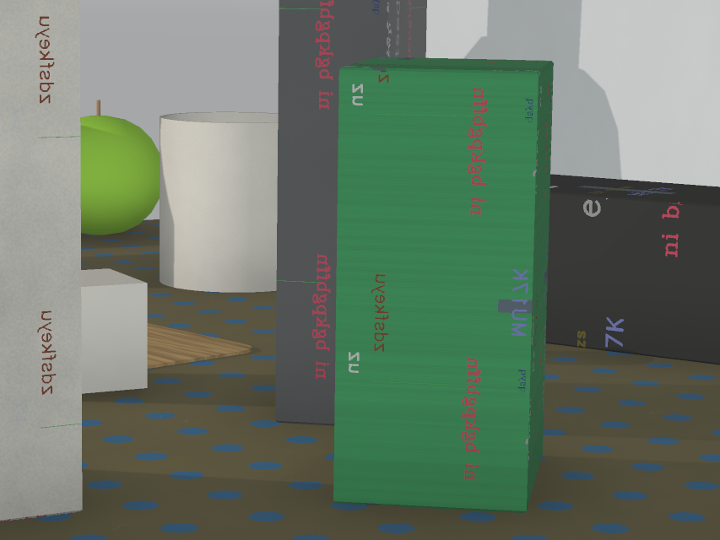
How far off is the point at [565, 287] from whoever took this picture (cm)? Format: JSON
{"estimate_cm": 95.5}
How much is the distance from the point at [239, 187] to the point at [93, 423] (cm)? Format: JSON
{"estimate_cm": 32.8}
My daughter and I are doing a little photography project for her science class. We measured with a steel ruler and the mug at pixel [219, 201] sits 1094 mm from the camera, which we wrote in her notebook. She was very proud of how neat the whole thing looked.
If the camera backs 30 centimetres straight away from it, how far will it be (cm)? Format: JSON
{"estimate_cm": 139.4}
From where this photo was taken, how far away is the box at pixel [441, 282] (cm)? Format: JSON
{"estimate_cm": 65.6}
